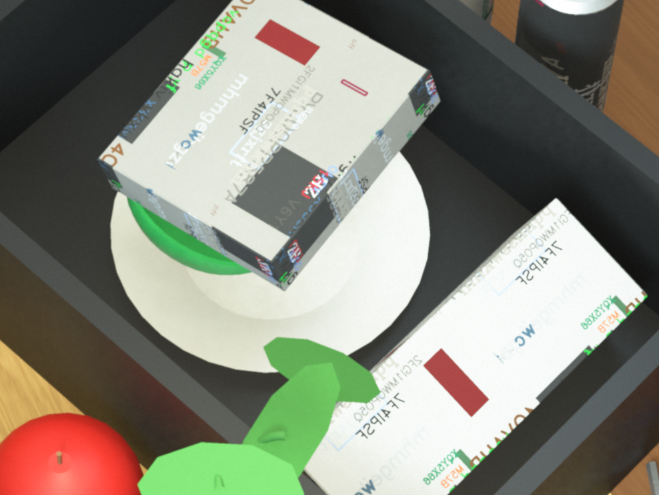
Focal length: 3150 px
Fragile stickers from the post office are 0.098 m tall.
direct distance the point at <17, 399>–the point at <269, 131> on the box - 0.2 m.
